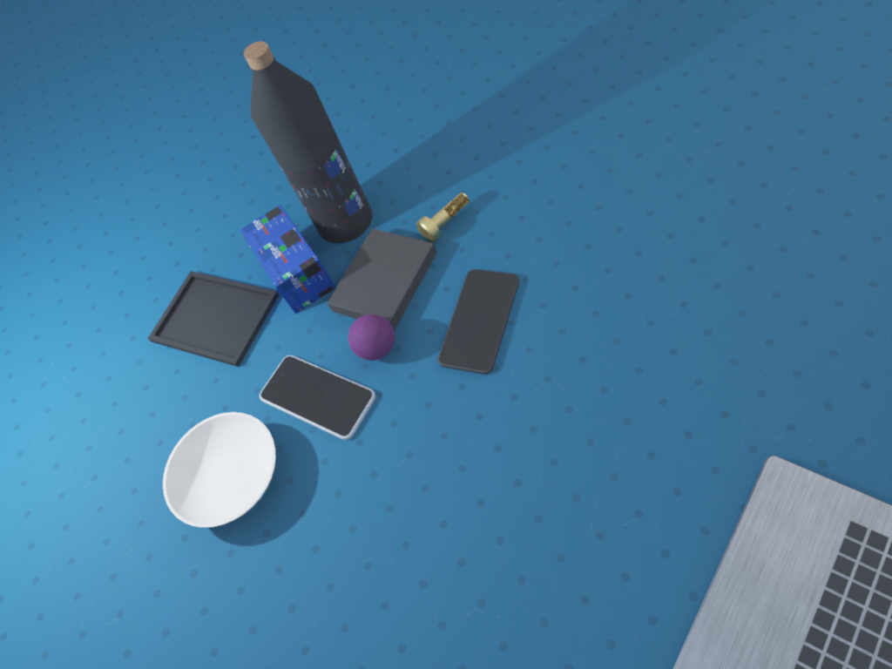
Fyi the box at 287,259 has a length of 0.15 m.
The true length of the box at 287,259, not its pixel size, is 0.15 m.
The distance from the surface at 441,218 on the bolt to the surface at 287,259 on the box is 0.227 m.
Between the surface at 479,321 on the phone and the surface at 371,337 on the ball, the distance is 0.147 m.
